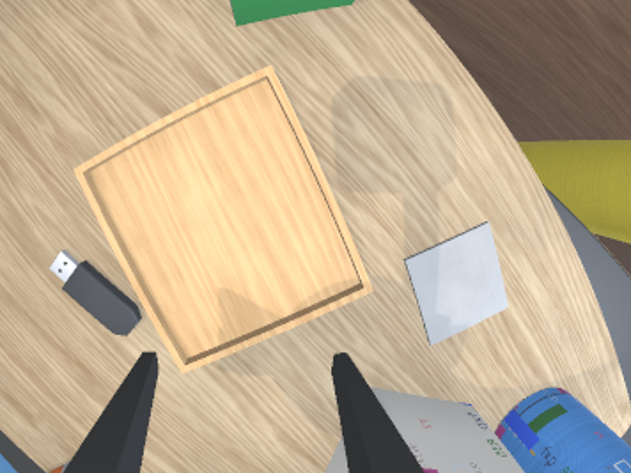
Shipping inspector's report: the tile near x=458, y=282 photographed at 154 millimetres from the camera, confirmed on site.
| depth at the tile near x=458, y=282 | 154 millimetres |
